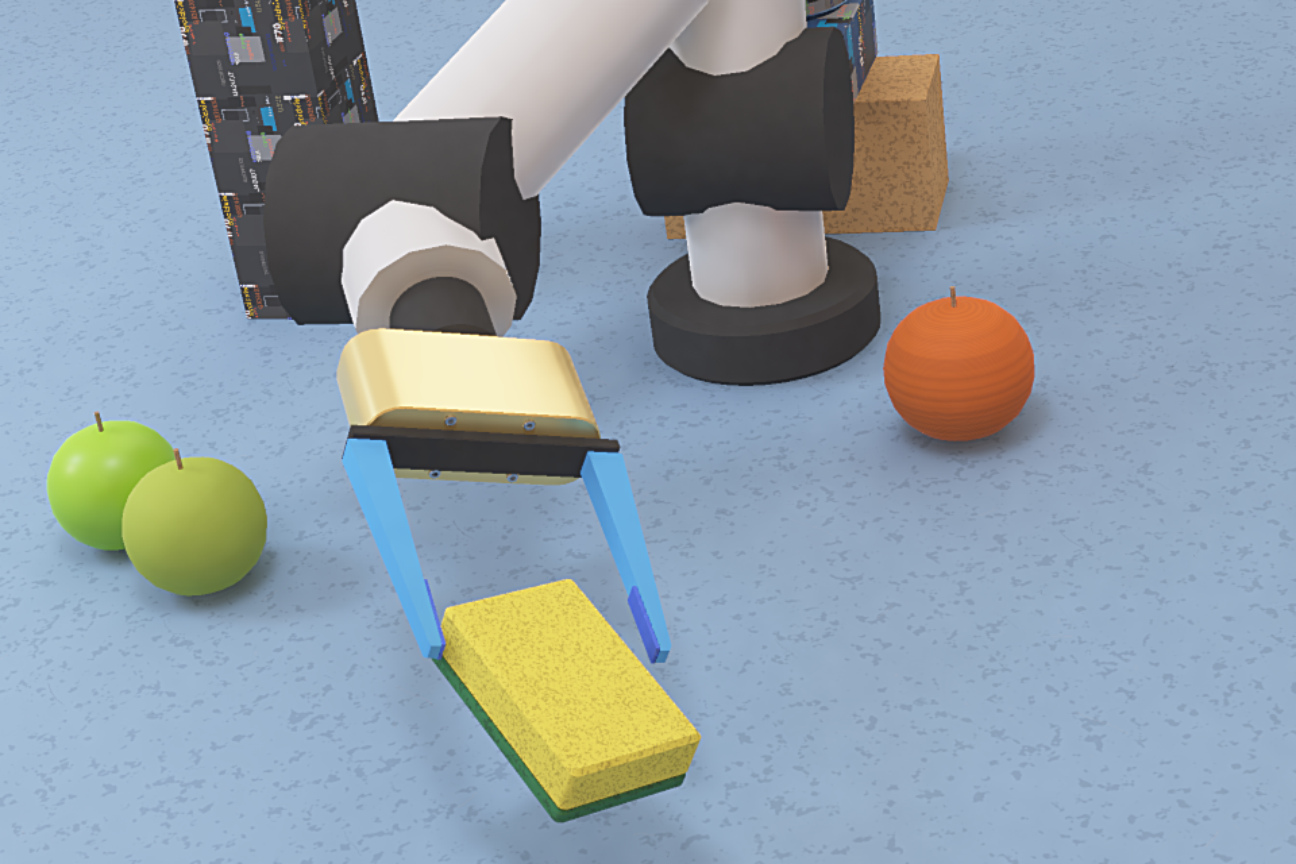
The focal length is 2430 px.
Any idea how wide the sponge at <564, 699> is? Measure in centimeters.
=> 6.2 cm
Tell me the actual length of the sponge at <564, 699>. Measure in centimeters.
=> 9.4 cm
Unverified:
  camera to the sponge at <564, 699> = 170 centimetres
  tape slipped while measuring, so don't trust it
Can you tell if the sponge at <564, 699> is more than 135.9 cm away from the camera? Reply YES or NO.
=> NO
